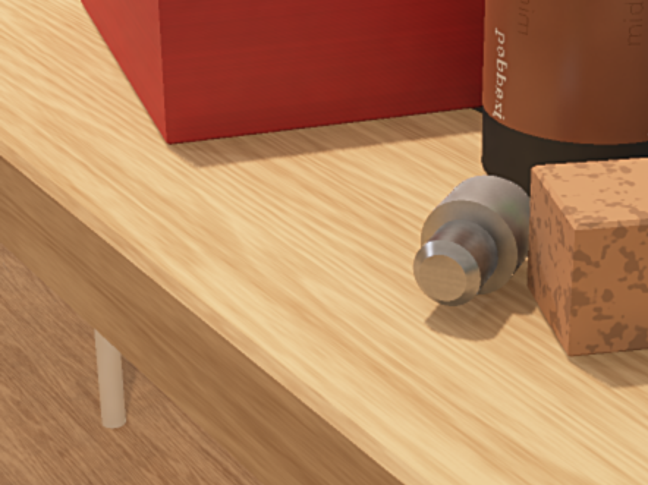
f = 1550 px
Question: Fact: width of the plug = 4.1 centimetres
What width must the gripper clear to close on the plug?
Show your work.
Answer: True span = 4.1 cm (as stated)
There's nothing to calculate: the width is 4.1 cm.
